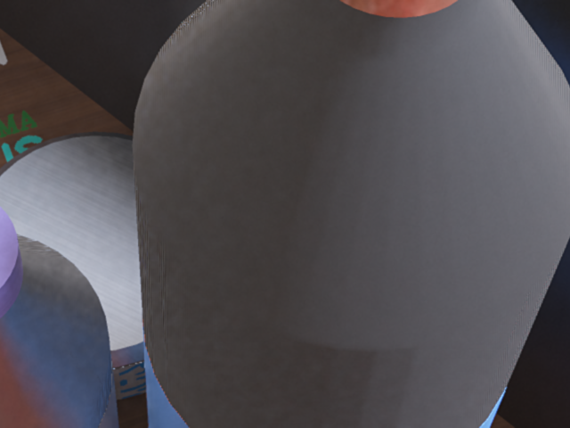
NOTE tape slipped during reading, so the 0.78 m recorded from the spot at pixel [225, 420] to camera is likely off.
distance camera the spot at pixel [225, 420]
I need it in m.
0.361 m.

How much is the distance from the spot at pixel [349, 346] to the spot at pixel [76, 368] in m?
0.121 m.

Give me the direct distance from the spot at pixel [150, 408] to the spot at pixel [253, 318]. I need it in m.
0.117 m.

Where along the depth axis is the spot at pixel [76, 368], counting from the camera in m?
0.412 m.

